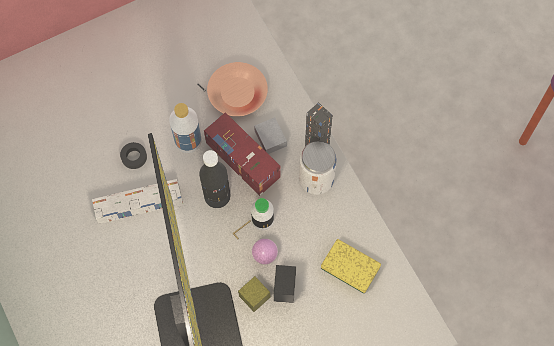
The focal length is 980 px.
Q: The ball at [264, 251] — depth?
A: 2.12 m
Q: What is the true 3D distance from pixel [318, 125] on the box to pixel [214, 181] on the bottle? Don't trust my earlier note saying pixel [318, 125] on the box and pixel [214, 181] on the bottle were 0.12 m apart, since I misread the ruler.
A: 0.25 m
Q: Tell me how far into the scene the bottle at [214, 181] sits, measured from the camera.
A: 2.08 m
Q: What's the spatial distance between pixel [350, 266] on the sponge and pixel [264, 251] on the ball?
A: 0.19 m
